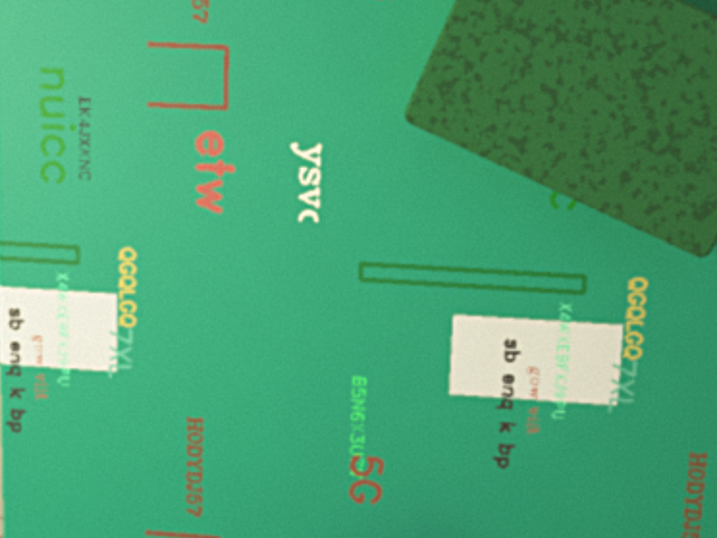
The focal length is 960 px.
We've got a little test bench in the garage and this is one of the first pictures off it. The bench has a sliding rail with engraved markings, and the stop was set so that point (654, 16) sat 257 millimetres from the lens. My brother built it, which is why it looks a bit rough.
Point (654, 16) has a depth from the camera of 257 millimetres.
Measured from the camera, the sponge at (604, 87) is 263 millimetres away.
